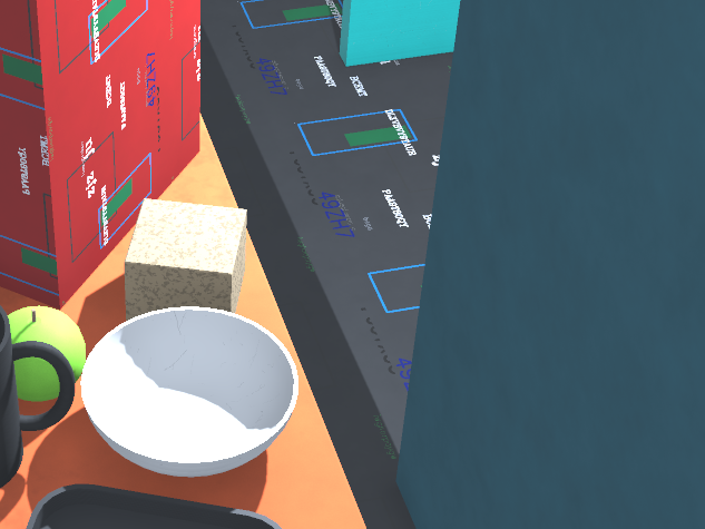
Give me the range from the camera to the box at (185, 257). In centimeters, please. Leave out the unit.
108.6
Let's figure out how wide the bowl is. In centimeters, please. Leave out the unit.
13.8
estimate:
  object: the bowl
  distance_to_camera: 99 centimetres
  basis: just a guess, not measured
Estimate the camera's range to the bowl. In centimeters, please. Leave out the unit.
107.1
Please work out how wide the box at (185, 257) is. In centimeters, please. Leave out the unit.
8.4
